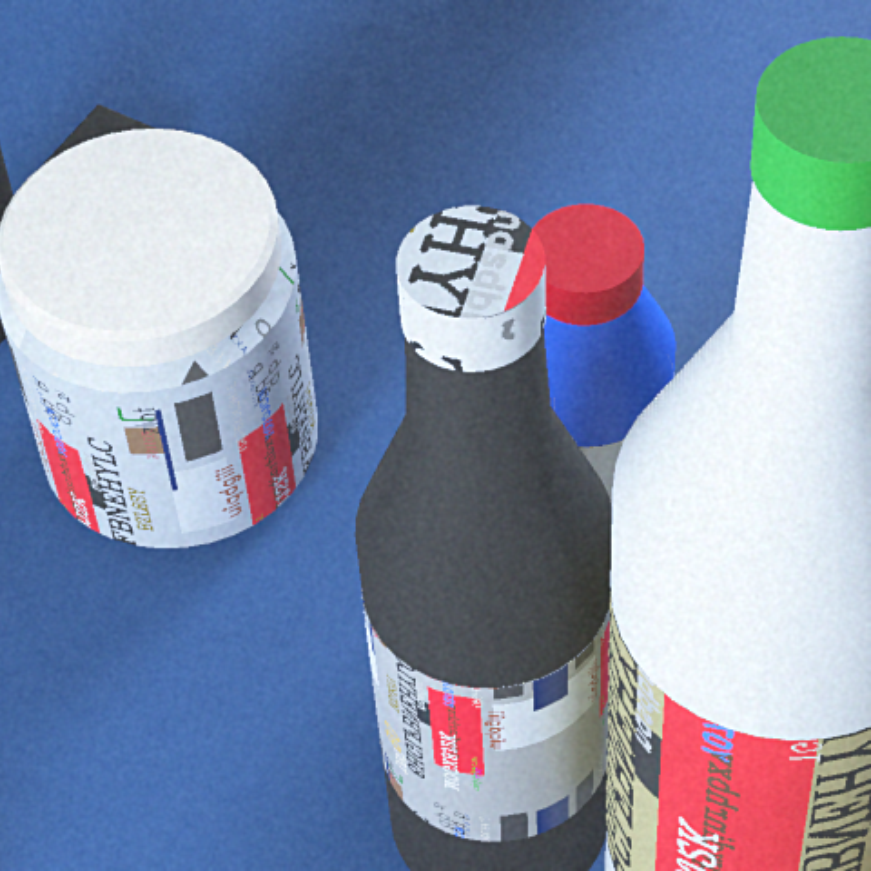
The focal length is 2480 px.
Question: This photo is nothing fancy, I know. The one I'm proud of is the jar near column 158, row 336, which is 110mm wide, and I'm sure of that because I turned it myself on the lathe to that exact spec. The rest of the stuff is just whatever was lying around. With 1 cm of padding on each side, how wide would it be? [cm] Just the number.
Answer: 13

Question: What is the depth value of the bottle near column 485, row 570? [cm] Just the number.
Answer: 73.4

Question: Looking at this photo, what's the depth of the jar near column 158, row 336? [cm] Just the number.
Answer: 89.6

